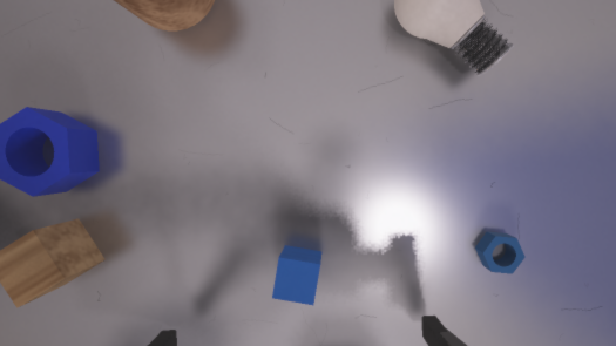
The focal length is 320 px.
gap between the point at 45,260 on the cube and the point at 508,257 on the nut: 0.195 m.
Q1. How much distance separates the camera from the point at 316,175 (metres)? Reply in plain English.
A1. That's 0.148 m.

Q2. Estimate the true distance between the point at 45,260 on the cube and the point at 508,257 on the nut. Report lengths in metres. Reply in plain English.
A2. It comes to 0.195 m.

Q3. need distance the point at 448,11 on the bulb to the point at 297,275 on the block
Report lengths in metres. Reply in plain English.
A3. Straight line: 0.118 m.

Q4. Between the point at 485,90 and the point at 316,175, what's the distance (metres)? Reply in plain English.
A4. 0.086 m

